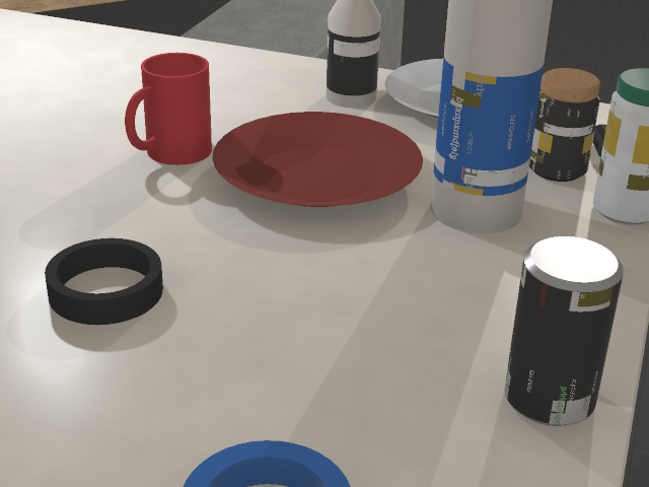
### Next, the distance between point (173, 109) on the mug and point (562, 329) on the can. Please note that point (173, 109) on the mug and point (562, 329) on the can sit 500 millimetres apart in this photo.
500 millimetres

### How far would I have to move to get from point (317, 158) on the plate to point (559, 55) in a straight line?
Straight line: 2533 millimetres.

